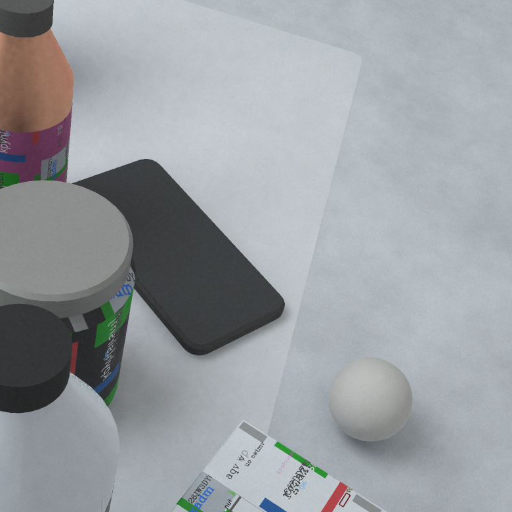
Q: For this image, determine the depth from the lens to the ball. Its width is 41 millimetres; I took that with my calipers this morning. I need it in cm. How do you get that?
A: Physical size = 4.1 cm (your figure)
Opposite edges: (340, 370), (400, 429)
Size in the image = √((400 − 340)² + (429 − 370)²) = 84 px
Focal length ≈ 940 px
Depth = focal length × physical size / size in the image = 940 × 4.1 / 84 = 45.9 cm
